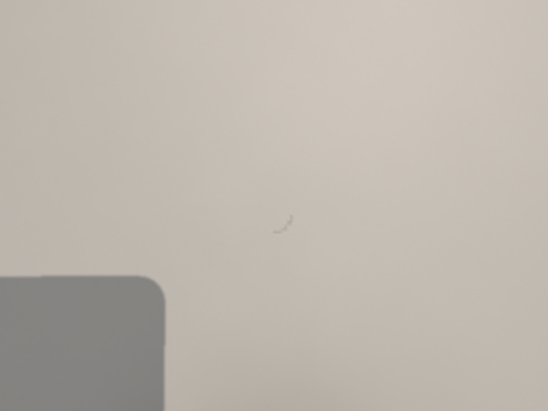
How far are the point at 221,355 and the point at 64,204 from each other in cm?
About 6 cm
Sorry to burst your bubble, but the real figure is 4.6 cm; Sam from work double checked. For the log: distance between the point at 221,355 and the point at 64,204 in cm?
4.6 cm
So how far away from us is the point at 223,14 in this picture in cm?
About 20.3 cm
